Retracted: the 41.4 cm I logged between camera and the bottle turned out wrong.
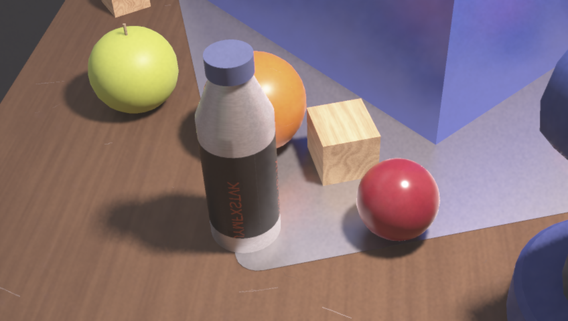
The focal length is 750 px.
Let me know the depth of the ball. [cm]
Looks like 49 cm.

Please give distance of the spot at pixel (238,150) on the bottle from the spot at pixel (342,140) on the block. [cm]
It's about 11.4 cm.

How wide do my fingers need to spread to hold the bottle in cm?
roughly 4.9 cm

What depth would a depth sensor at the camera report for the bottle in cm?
46.1 cm, roughly.

